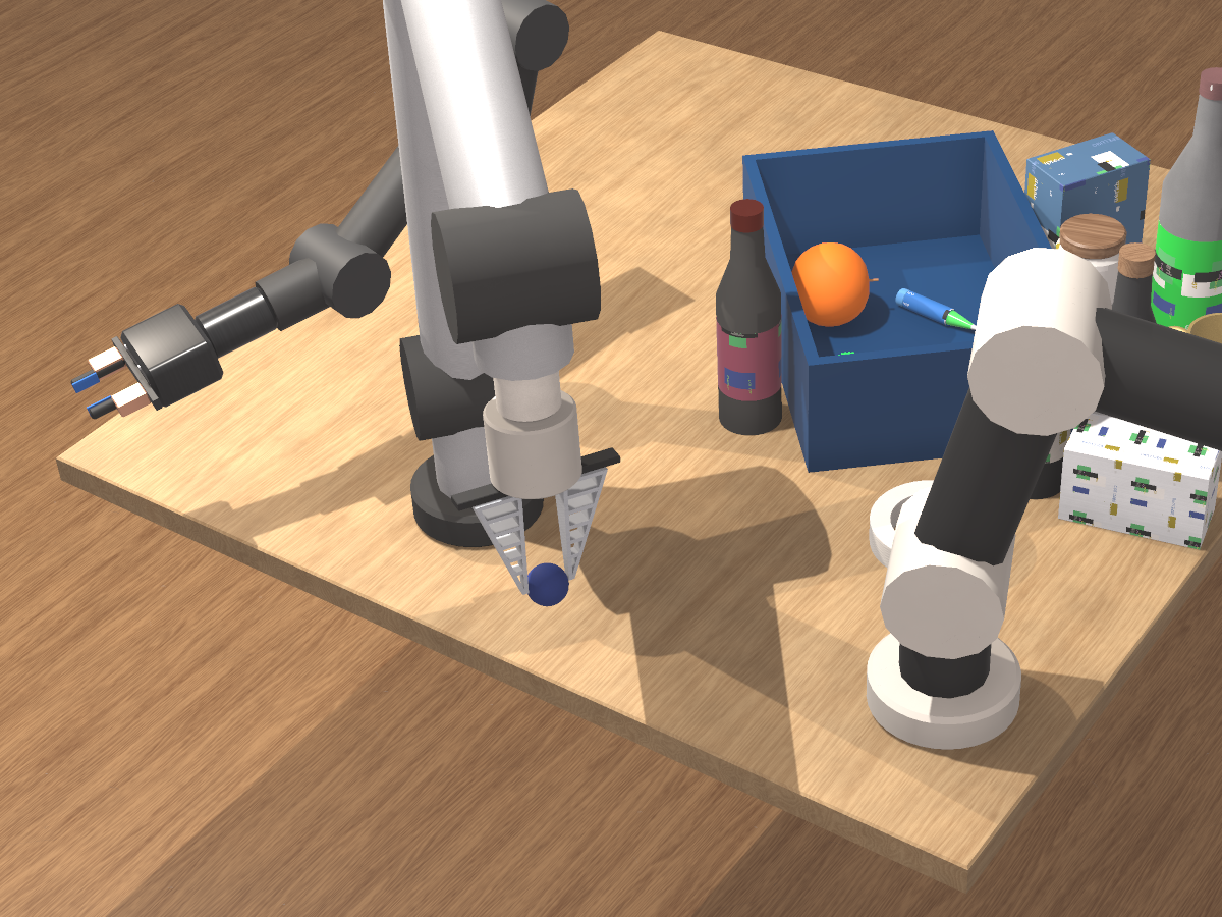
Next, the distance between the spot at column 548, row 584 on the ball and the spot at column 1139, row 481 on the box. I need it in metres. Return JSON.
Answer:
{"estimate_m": 0.59}
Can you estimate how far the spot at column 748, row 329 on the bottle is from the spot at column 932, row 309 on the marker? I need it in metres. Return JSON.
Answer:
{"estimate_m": 0.28}
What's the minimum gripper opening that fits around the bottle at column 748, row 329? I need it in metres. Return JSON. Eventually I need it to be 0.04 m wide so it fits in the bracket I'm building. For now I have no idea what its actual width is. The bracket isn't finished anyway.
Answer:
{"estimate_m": 0.06}
